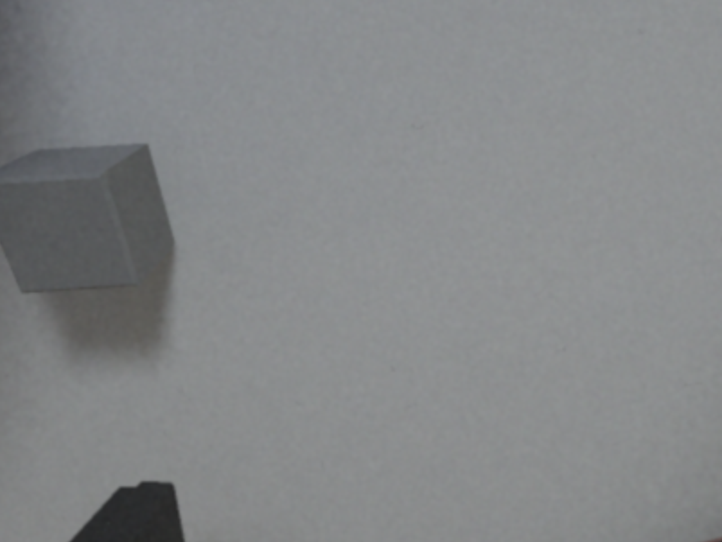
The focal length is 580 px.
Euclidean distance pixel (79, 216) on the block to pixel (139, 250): 13 millimeters
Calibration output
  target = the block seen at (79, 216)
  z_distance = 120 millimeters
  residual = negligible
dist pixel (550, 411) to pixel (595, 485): 36 millimeters
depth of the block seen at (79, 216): 120 millimeters
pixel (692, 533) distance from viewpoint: 186 millimeters
